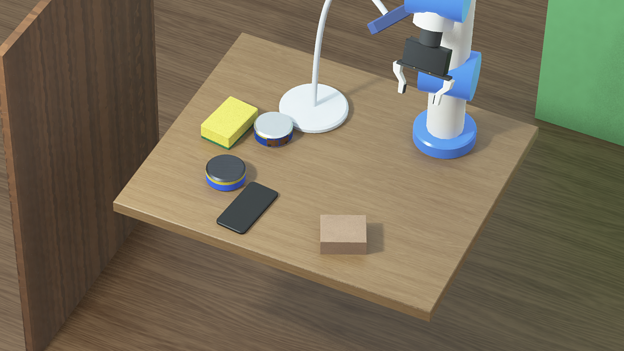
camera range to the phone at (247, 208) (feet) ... 15.5
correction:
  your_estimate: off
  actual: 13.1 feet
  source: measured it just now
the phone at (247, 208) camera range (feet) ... 13.1
